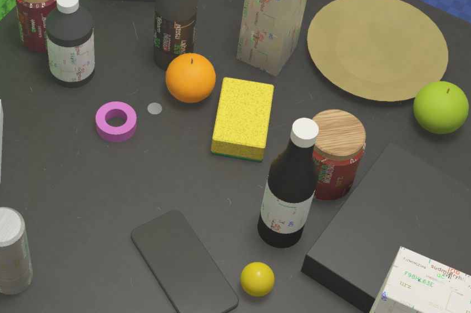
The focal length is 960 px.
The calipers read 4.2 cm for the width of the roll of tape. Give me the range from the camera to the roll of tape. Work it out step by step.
True size = 4.2 cm (as stated)
Opposite edges: (95, 121), (135, 121)
Size in the image = 135 - 95 = 40 px
Depth = focal length · true size / size in the image = 960 · 4.2 / 40 = 100.8 cm
